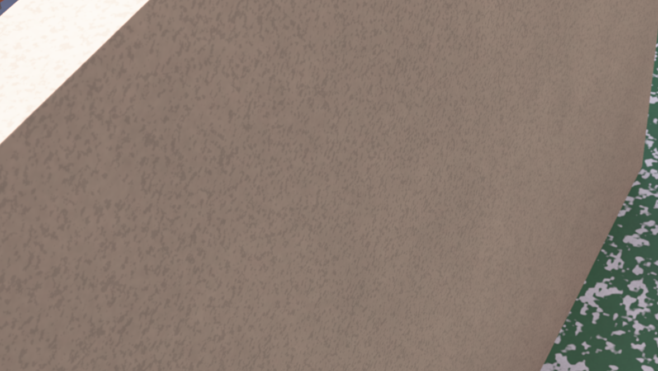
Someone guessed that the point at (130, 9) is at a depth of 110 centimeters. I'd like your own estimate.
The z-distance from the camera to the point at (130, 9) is 11.2 centimeters.
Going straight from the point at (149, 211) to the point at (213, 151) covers 1.3 centimeters.
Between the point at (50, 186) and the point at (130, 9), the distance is 2 centimeters.
